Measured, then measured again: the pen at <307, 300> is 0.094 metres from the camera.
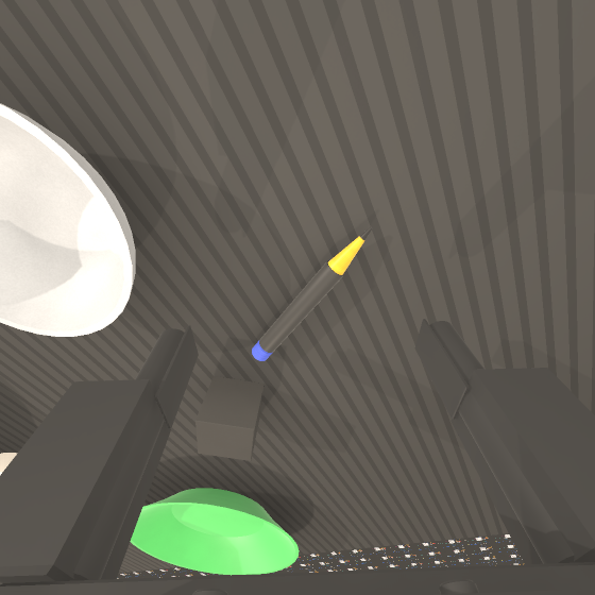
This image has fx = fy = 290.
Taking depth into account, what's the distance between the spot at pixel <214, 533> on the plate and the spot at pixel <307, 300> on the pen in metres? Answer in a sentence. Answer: The distance from the spot at pixel <214, 533> on the plate to the spot at pixel <307, 300> on the pen is 0.216 metres.
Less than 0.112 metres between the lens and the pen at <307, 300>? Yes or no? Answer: yes
